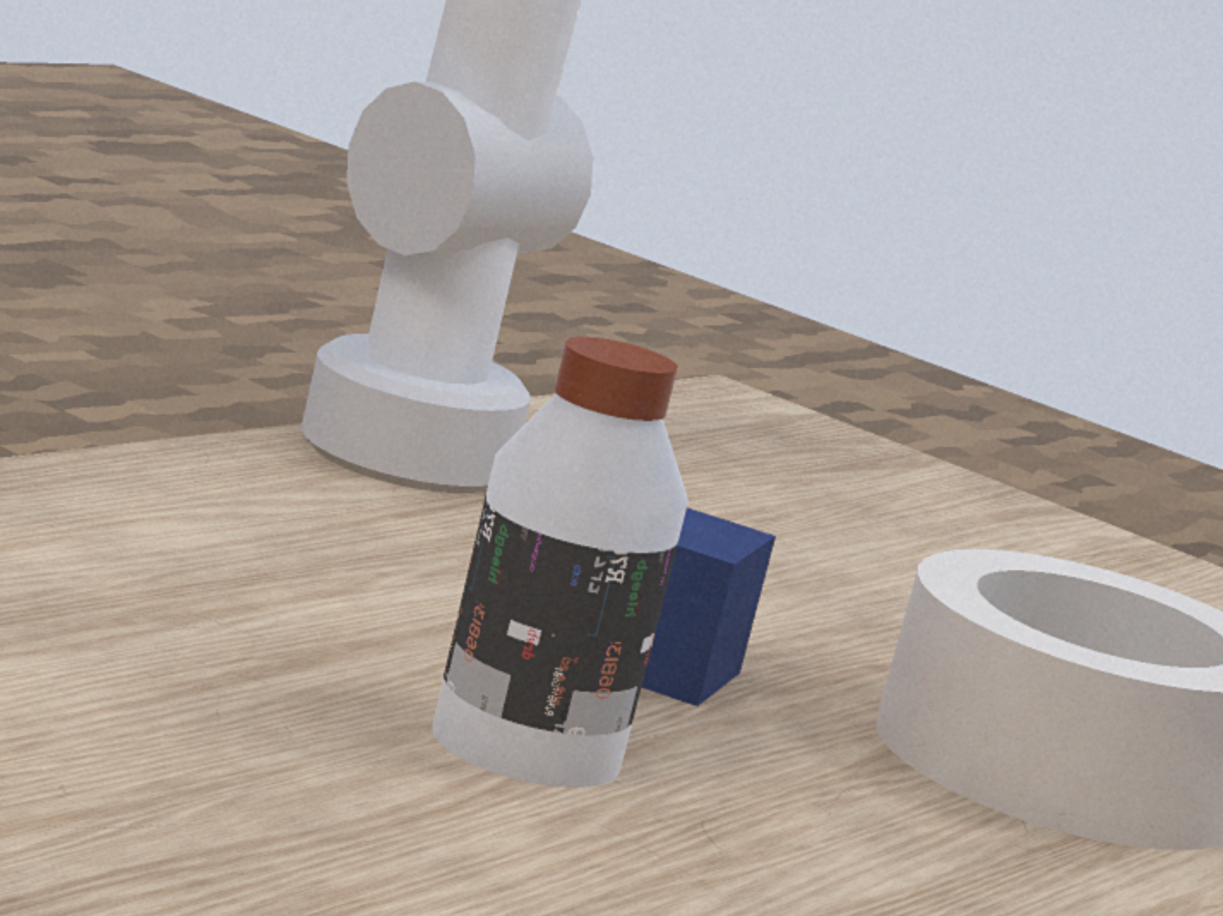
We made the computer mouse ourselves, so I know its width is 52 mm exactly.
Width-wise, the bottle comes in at 51 mm.
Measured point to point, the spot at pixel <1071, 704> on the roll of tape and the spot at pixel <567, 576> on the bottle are 158 mm apart.
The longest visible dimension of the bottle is 117 mm.
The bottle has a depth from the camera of 830 mm.
